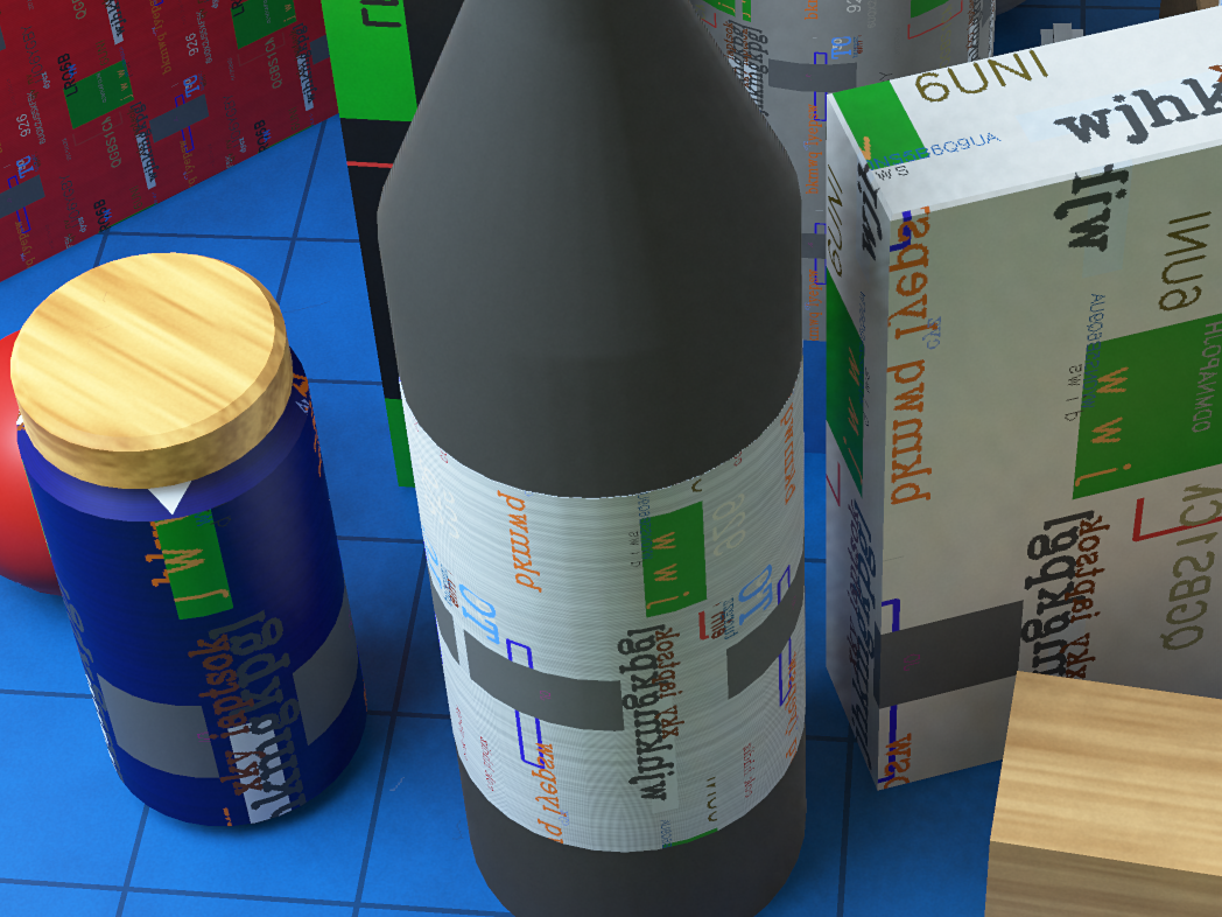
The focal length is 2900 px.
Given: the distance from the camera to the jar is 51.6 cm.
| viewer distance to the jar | 51.6 cm |
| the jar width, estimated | 5.2 cm |
